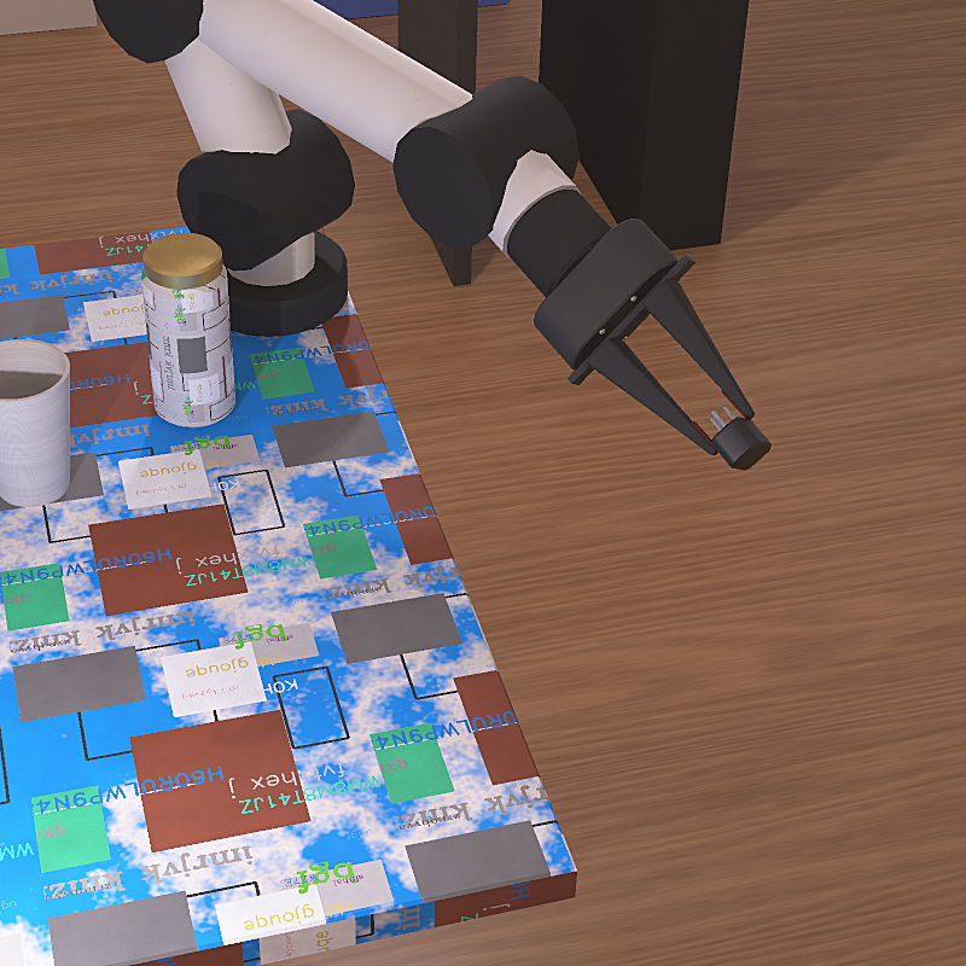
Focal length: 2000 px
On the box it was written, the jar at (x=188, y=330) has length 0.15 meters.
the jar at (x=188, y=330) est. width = 0.06 meters.
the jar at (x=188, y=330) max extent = 0.15 meters.
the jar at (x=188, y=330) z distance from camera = 1.47 meters.
